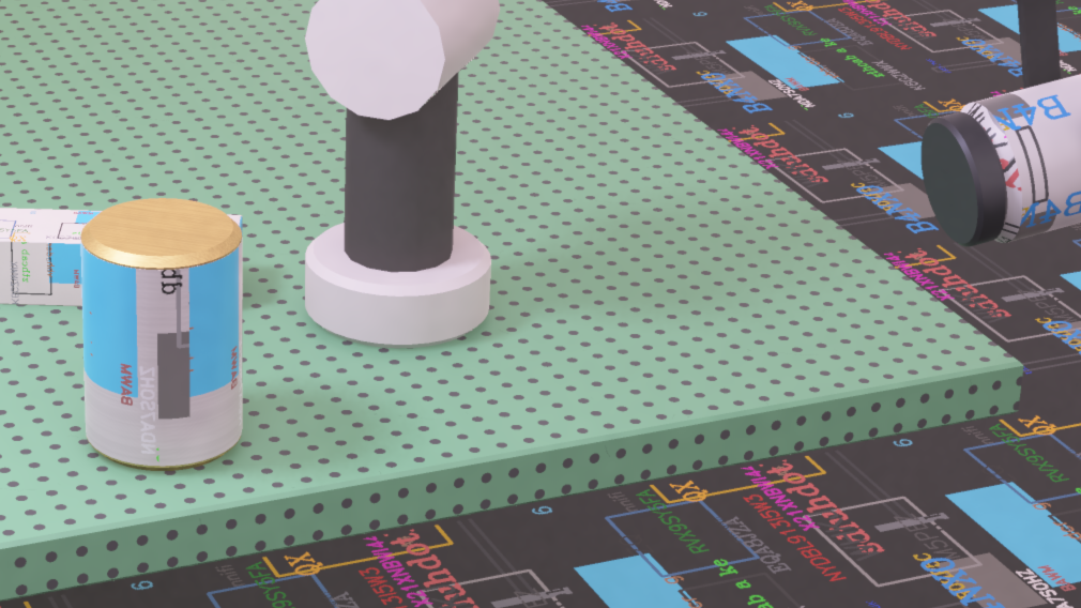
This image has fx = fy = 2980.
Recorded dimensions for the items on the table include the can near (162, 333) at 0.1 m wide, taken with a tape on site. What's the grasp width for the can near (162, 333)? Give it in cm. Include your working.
Real size = 10.0 cm (from the question)
No estimate is needed, so the answer is 10.0 cm.
